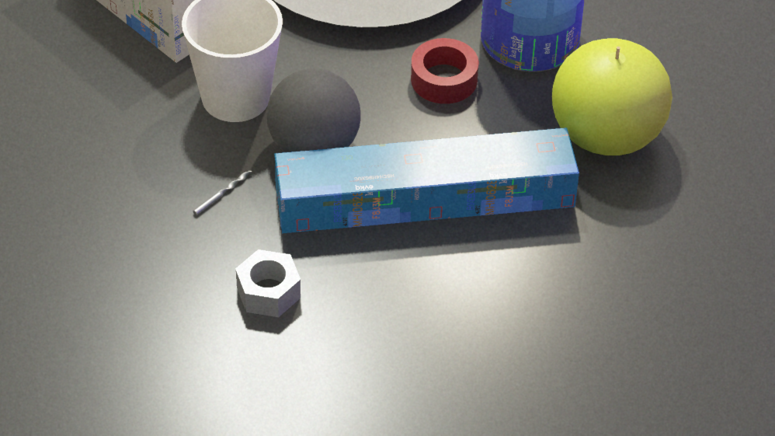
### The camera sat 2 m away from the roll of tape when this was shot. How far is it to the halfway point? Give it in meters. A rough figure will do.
1 m.

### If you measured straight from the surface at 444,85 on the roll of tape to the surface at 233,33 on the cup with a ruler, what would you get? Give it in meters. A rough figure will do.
Roughly 0.2 m.

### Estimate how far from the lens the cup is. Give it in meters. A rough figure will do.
Roughly 2 m.

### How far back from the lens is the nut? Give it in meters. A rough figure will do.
Roughly 1.9 m.

